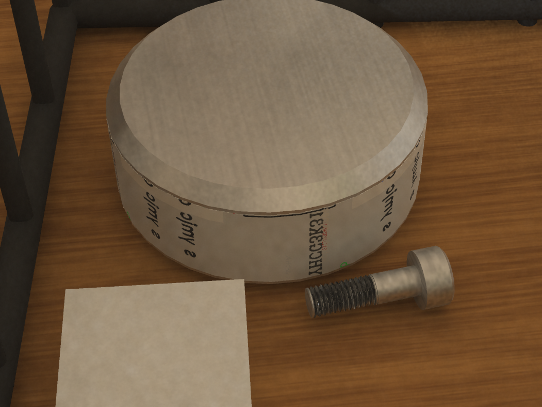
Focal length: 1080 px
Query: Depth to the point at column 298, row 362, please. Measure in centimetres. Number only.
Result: 26.6
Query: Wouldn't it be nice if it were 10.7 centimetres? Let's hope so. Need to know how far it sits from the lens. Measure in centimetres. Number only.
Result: 26.6
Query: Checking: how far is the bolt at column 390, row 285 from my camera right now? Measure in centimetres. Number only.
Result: 26.8
